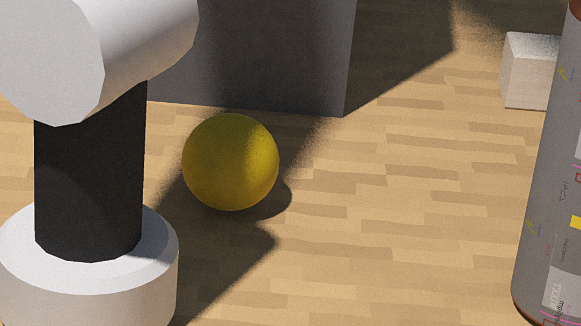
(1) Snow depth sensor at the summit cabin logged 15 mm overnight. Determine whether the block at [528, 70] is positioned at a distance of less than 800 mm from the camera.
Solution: yes
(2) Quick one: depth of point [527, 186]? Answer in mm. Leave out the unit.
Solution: 635
